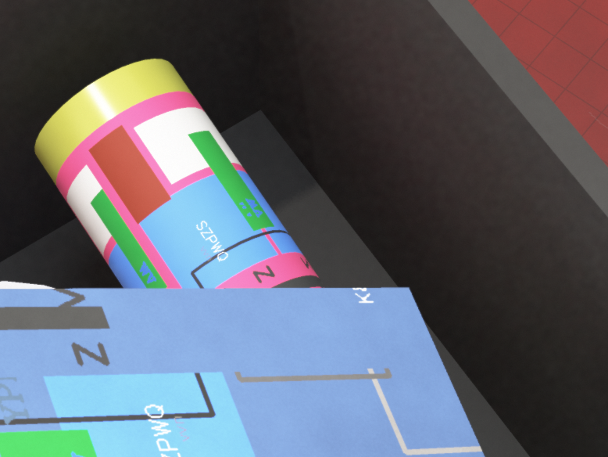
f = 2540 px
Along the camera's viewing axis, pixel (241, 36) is 100 centimetres out.
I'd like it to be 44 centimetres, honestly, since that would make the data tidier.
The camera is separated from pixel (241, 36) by 100 centimetres.
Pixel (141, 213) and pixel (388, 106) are 10.3 centimetres apart.
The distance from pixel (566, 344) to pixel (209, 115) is 21.7 centimetres.
